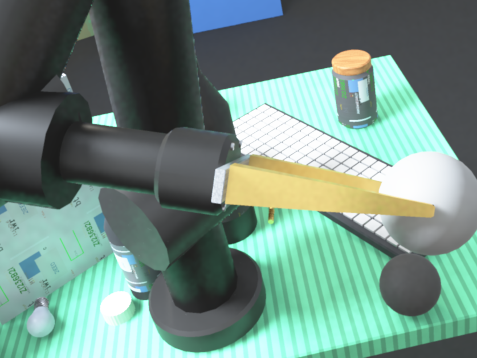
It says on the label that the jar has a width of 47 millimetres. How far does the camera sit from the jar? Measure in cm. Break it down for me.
Actual span = 4.7 cm (given)
Edges: (334, 91), (375, 87)
Apparent span = √((375 - 334)² + (91 - 87)²) = 41 px
Focal length ≈ 610 px
Depth = focal length × actual span / apparent span = 610 × 4.7 / 41 = 69.9 cm
